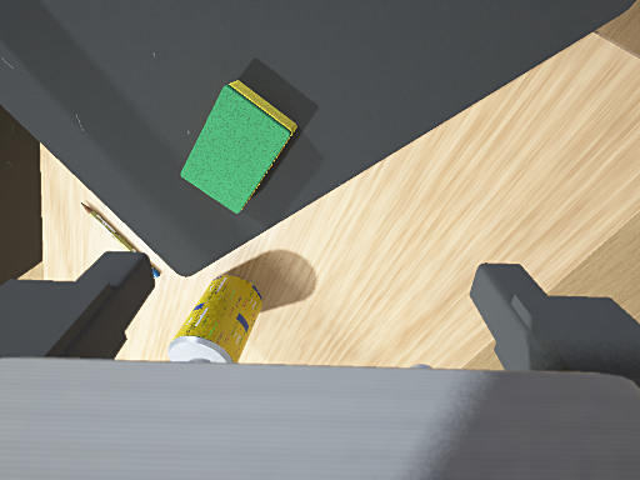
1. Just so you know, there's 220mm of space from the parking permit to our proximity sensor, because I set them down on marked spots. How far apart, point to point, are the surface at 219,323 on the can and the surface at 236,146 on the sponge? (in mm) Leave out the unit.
185
